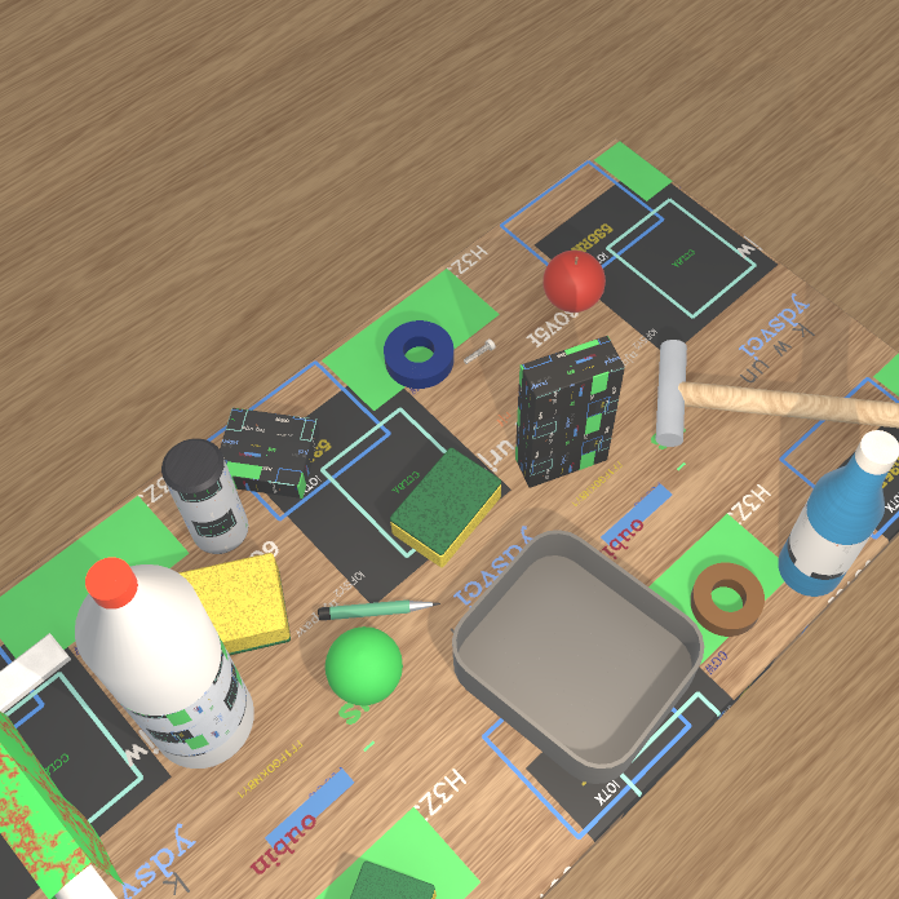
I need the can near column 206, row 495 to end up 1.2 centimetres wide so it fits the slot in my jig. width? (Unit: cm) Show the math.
Depth ~ 105.1 cm
Edges: (178, 509), (233, 483)
Span in the image = sqrt((233 - 178)**2 + (509 - 483)**2) = 61 px
Focal length ~ 1210 px
True span = depth * span in the image / focal length = 105.1 * 61 / 1210 = 5.3 cm
